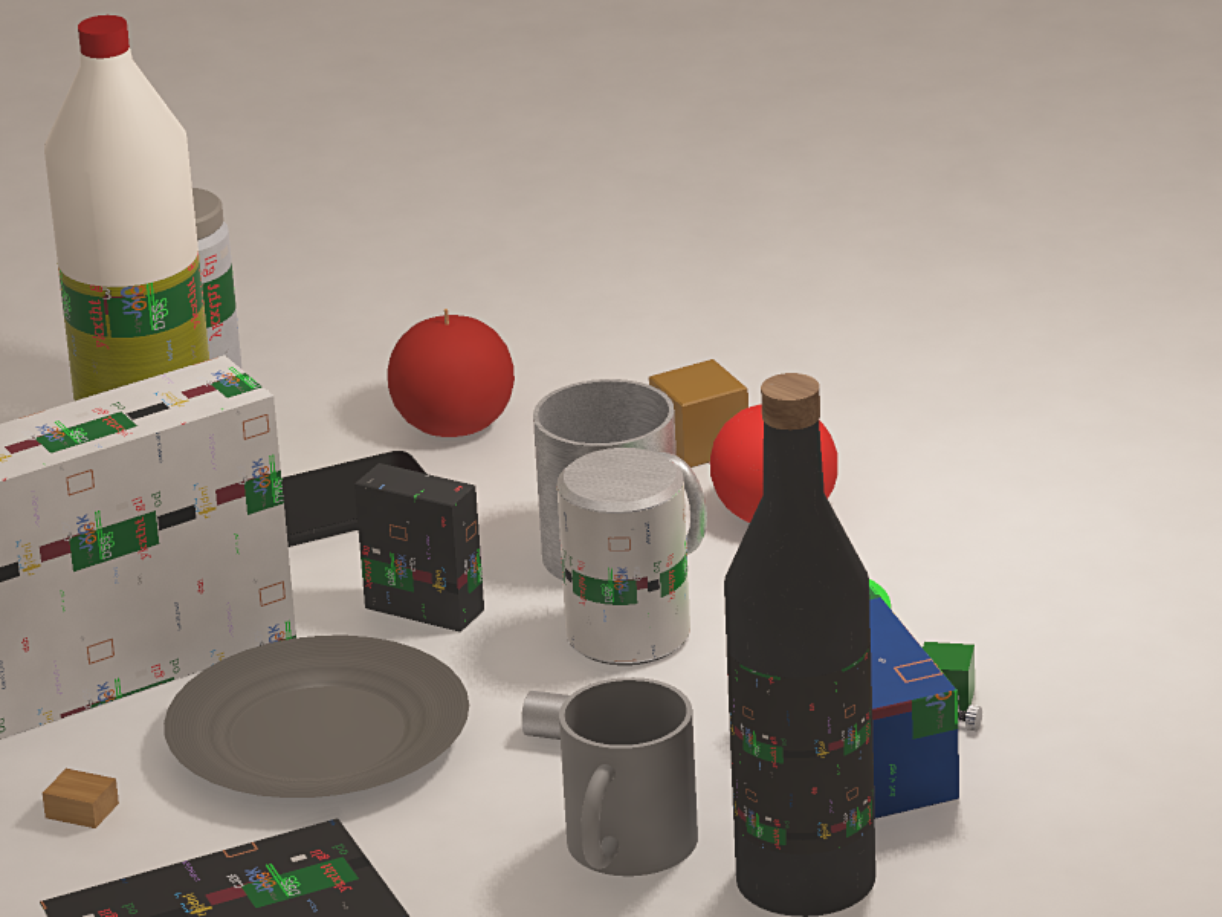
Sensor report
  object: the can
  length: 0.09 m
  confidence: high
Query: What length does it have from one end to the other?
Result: 0.09 m
